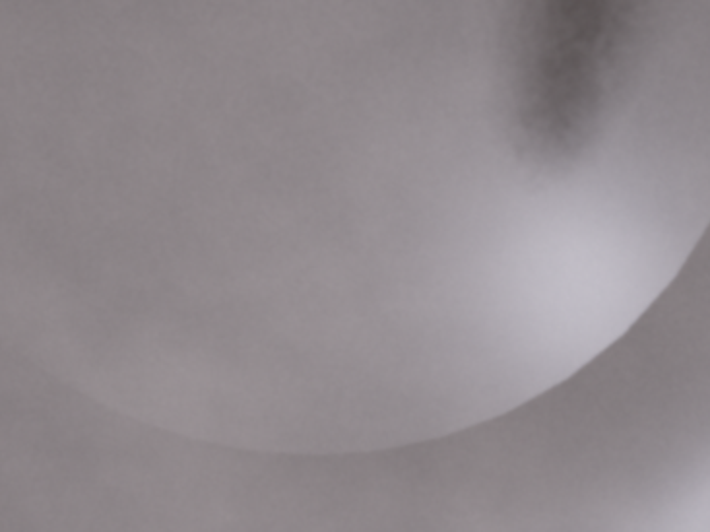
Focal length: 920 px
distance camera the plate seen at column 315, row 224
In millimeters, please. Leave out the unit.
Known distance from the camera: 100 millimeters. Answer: 100
